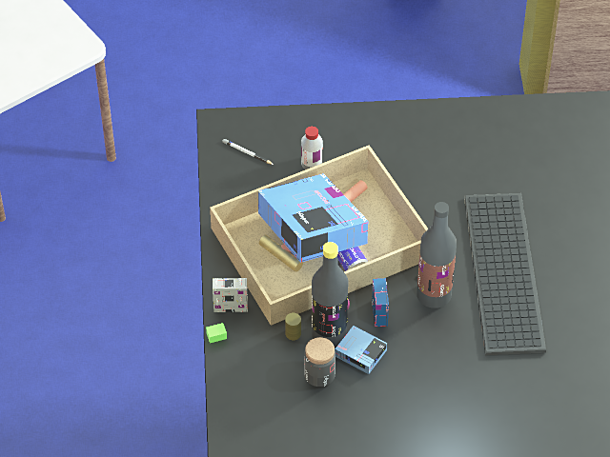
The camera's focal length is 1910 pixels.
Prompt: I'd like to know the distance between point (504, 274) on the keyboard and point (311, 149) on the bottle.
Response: 53 centimetres

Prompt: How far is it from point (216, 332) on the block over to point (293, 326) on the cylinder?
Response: 17 centimetres

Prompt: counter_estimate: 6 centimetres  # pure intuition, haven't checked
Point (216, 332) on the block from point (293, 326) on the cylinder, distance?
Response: 17 centimetres

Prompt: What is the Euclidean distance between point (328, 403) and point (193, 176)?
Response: 172 centimetres

